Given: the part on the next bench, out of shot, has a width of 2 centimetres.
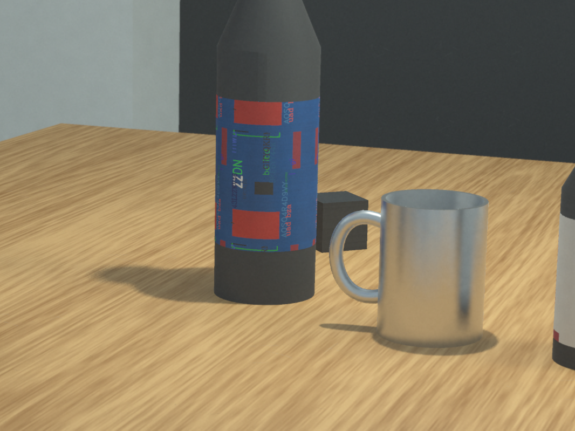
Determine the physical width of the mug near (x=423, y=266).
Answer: 11 centimetres.
